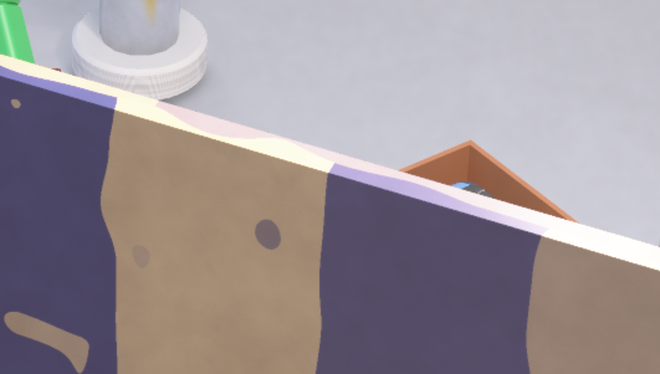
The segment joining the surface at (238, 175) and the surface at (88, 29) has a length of 1.1 m.
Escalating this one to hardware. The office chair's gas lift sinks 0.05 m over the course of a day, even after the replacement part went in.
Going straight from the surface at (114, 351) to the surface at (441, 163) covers 0.8 m.
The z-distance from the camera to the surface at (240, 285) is 2.16 m.
